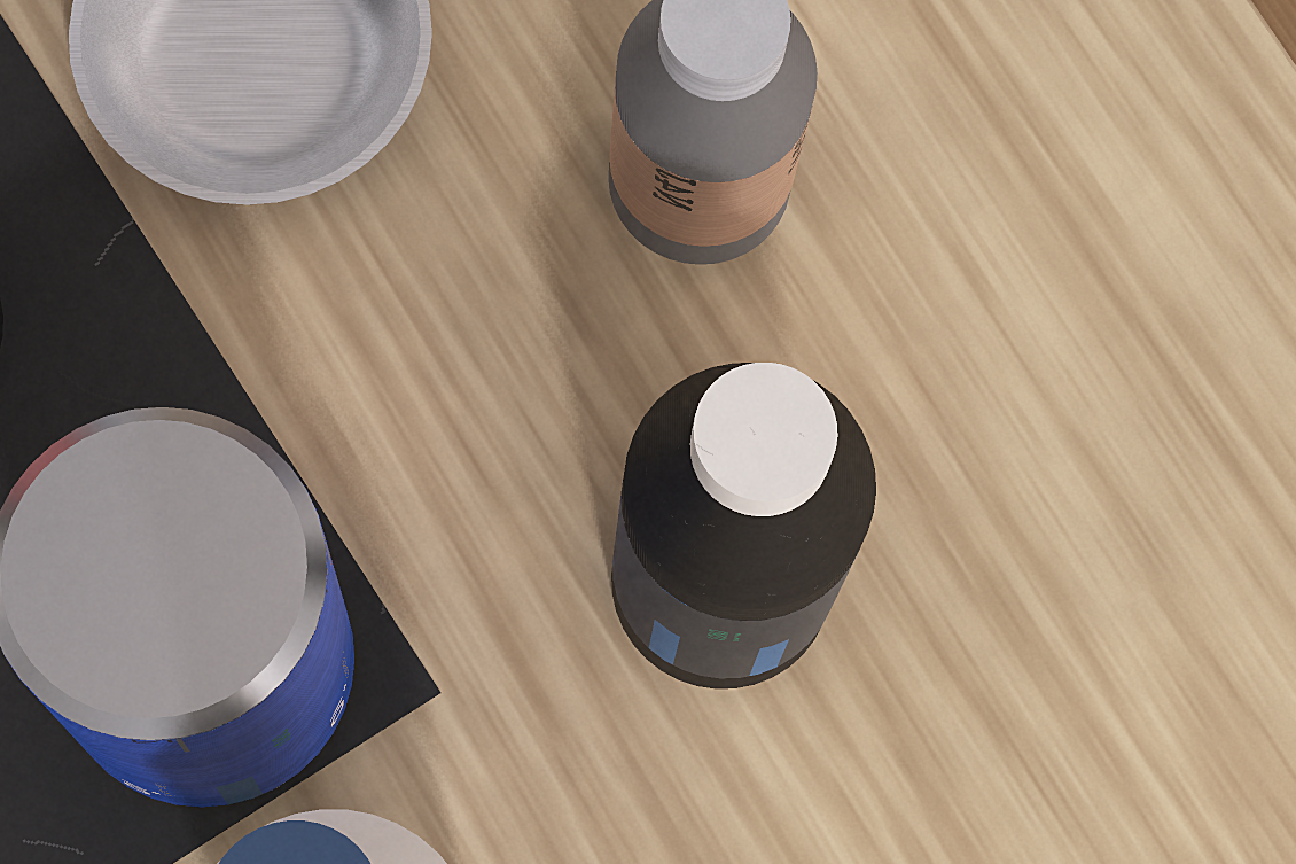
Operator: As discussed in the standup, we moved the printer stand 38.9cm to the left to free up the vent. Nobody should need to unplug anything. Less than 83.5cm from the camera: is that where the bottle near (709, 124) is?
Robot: yes
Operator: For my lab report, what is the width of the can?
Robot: 7.3cm
